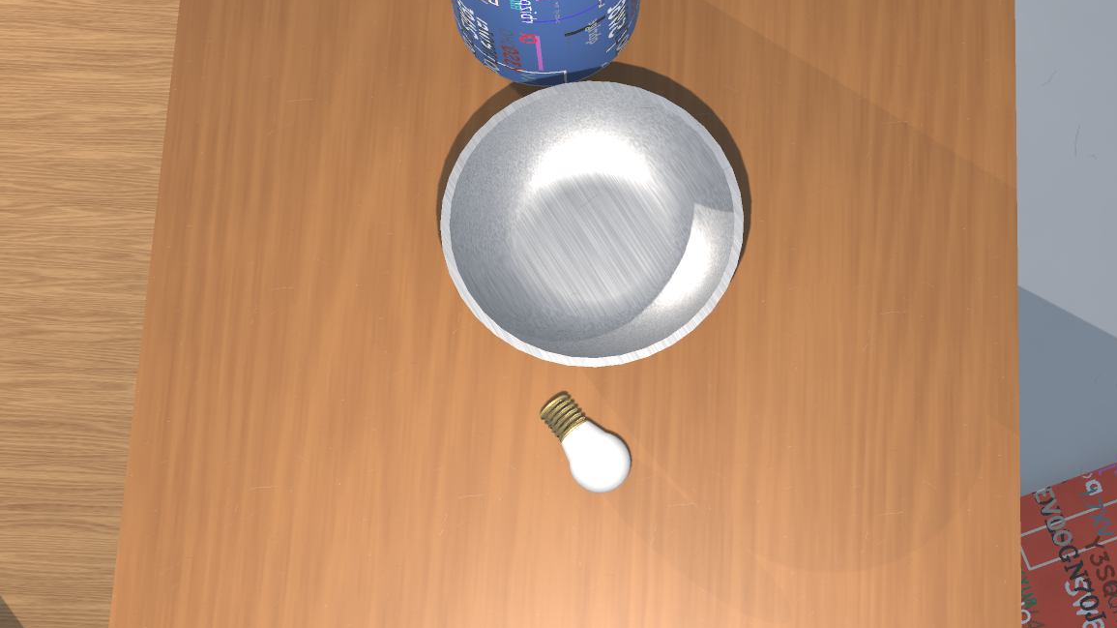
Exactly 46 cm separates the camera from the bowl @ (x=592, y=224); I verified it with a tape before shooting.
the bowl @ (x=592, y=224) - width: 7 cm
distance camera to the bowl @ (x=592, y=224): 46 cm
